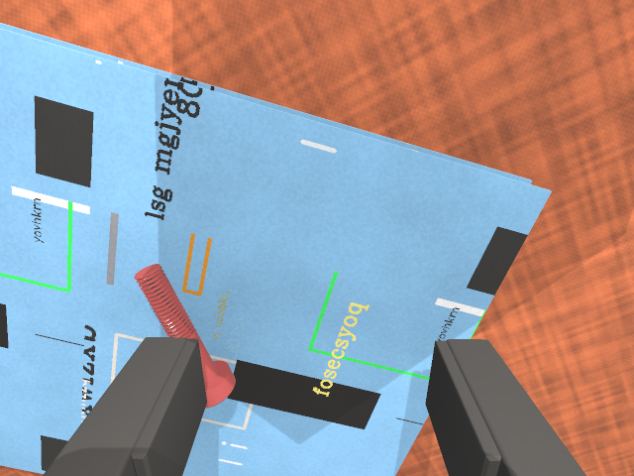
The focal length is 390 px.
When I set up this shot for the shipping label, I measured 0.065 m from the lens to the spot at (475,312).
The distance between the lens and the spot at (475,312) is 0.065 m.
